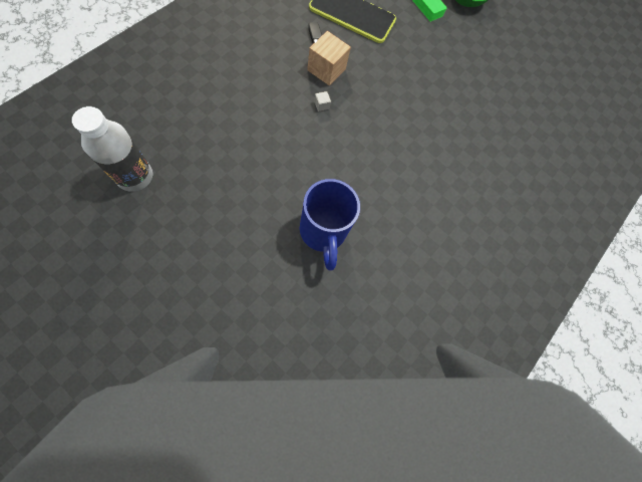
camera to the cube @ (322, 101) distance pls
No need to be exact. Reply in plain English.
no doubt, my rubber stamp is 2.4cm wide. The depth is 54cm.
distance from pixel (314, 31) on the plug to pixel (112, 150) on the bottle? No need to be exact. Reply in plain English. That's roughly 39cm.
